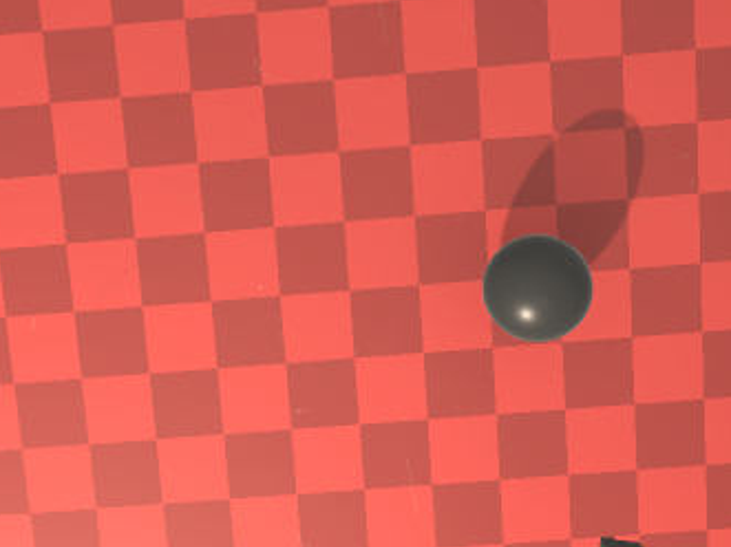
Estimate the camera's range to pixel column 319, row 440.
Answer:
about 0.403 m
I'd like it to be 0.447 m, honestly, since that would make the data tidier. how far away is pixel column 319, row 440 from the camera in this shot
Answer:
about 0.403 m
